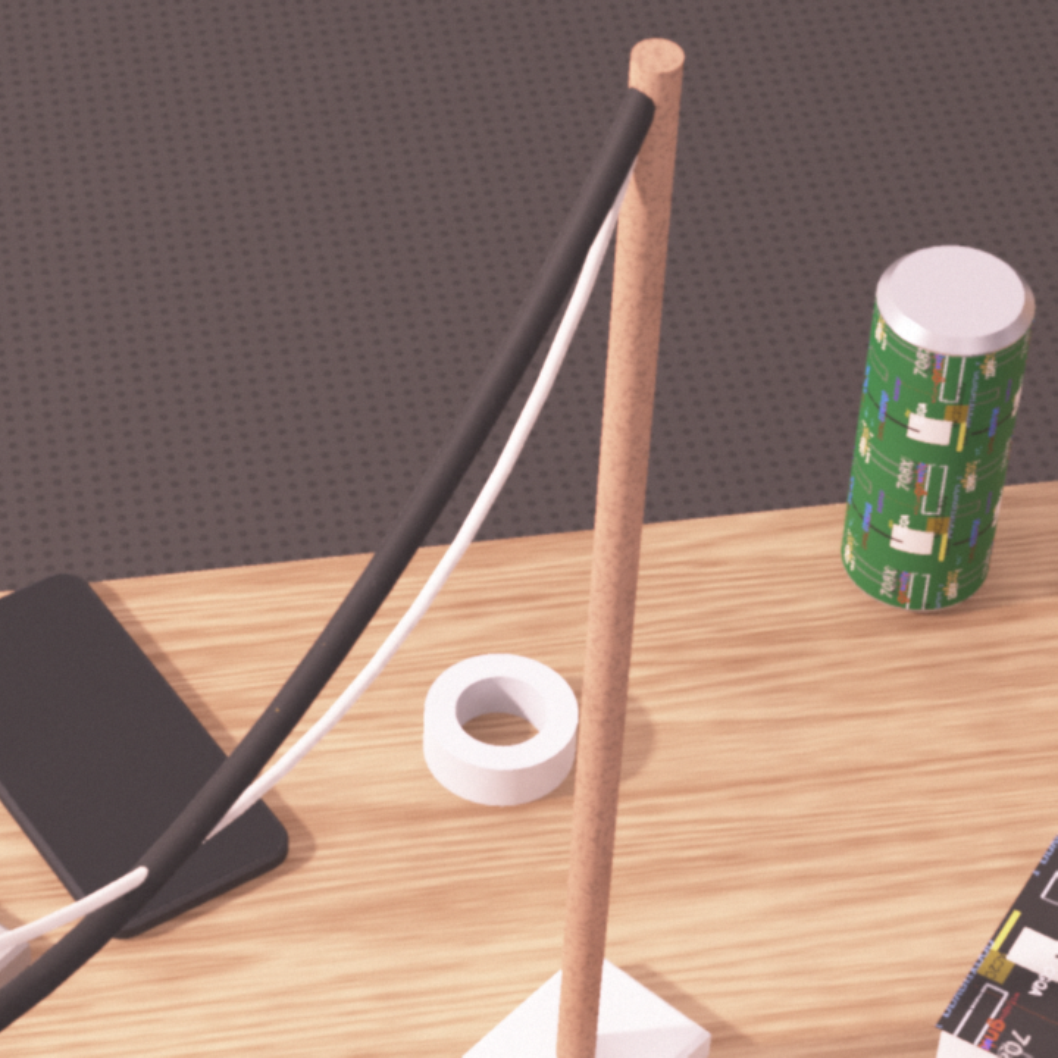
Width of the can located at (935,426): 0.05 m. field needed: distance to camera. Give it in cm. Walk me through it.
Physical size ≈ 5.0 cm (as stated)
Endpoints: (858, 417), (1011, 439)
Size in the image = sqrt((1011 - 858)^2 + (439 - 417)^2) = 155 px
Focal length ≈ 4090 px
Distance from the camera = focal length * physical size / size in the image = 4090 * 5.0 / 155 = 131.9 cm
